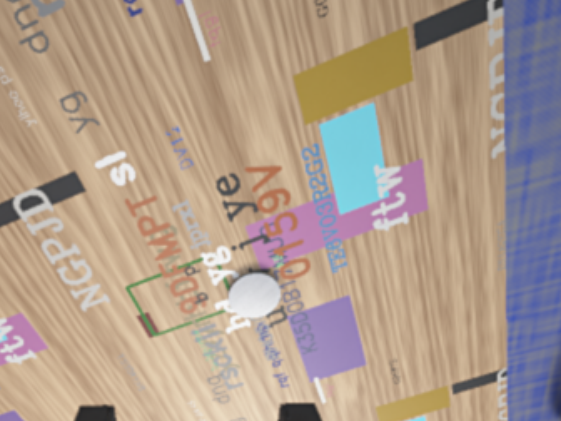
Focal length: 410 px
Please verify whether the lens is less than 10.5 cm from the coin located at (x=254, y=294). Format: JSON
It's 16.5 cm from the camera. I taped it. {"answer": false}
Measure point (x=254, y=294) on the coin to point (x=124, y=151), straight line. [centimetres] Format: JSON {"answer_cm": 7.5}
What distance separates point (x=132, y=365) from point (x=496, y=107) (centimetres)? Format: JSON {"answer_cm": 16.7}
